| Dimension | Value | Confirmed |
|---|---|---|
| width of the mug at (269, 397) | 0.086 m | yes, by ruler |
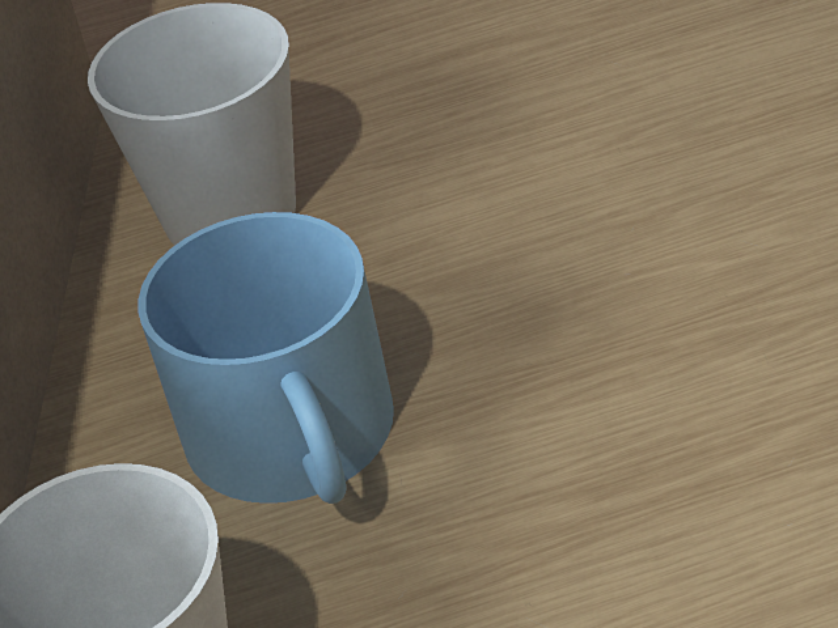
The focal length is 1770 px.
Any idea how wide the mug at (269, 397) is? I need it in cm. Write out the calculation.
True size = 8.6 cm (as stated)
There's nothing to calculate: the width is 8.6 cm.
